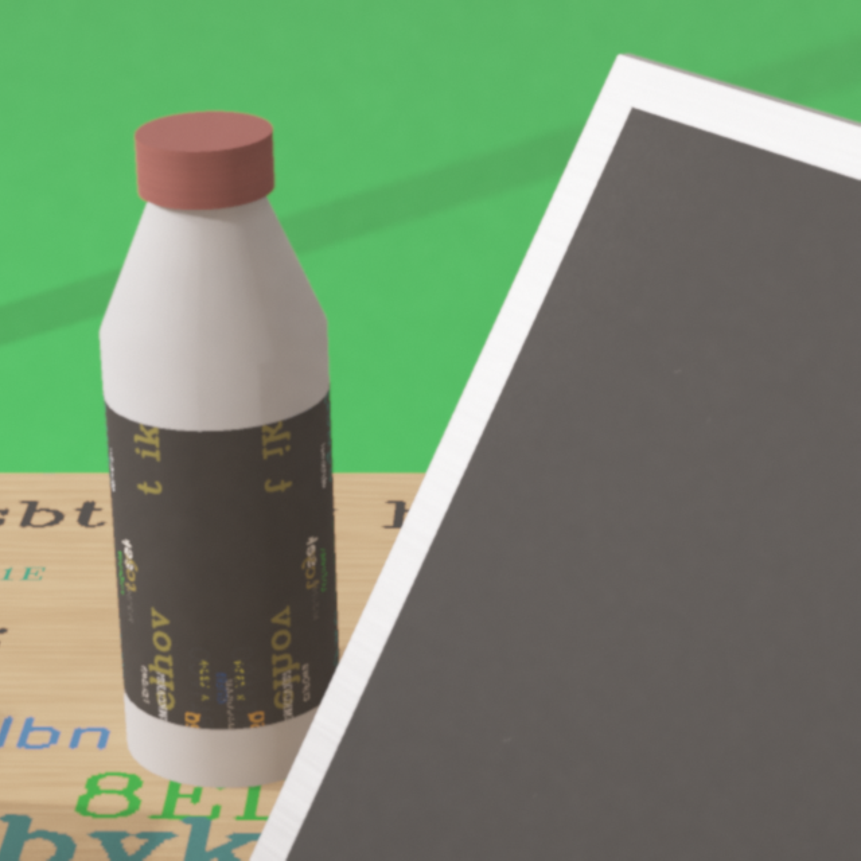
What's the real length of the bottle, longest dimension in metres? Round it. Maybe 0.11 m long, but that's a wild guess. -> 0.15
